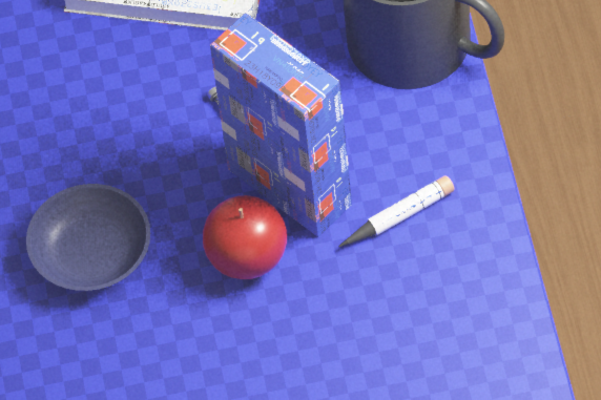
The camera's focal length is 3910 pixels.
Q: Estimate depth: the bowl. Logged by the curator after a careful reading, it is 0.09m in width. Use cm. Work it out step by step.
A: Real span = 9.0 cm (your figure)
Endpoints: (26, 237), (149, 237)
Span in pixels = 149 - 26 = 123 px
Distance from the camera = focal length * real span / span in pixels = 3910 * 9.0 / 123 = 286.1 cm
